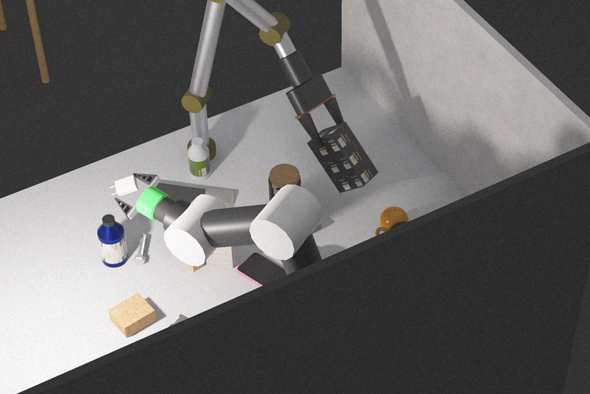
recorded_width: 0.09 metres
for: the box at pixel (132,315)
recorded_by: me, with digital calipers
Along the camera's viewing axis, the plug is 2.94 metres out.
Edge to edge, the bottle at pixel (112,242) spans 0.06 metres.
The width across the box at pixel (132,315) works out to 0.09 metres.
